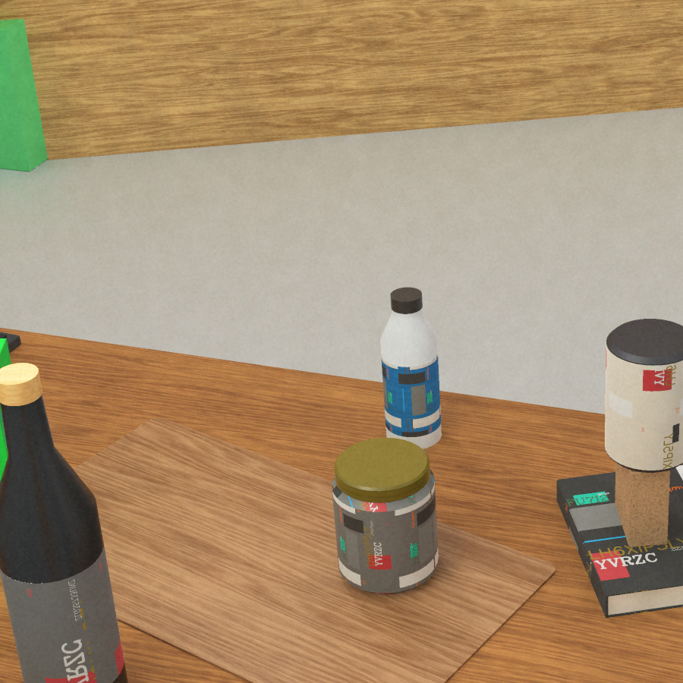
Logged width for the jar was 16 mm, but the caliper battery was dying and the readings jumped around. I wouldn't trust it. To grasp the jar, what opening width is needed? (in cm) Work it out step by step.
Distance from the camera: about 131.3 cm
Opposite edges: (334, 518), (435, 513)
Span in the image = sqrt((435 - 334)^2 + (518 - 513)^2) = 101 px
Focal length: about 1570 px
True span = distance from the camera * span in the image / focal length = 131.3 * 101 / 1570 = 8.4 cm
